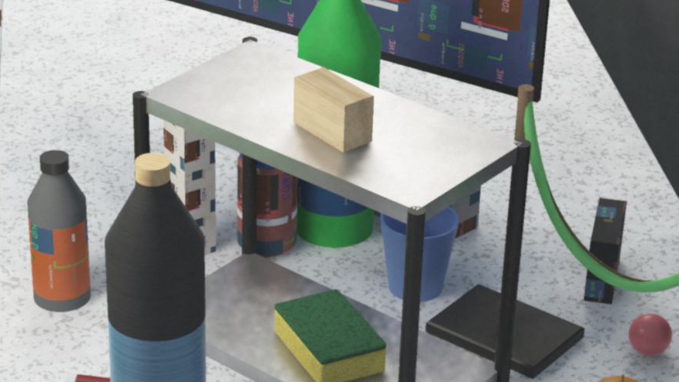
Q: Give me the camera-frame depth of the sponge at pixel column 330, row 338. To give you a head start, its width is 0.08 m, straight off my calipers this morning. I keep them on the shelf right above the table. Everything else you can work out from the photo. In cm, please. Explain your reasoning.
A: Actual size ≈ 8.0 cm (given)
Edge pixels: (299, 362), (358, 314)
Size in pixels = √((358 − 299)² + (362 − 314)²) = 76 px
Focal length ≈ 1910 px
Distance = focal length × actual size / size in pixels = 1910 × 8.0 / 76 = 201.1 cm
